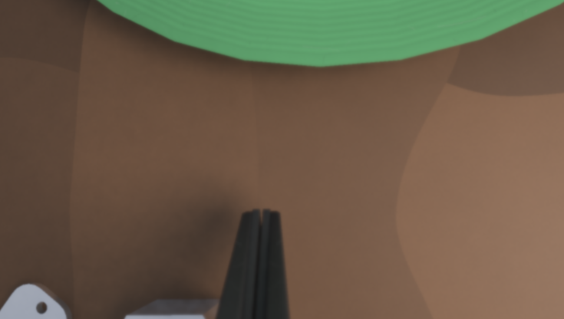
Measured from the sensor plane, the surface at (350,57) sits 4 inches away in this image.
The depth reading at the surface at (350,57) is 4 inches.
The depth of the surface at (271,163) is 5 inches.
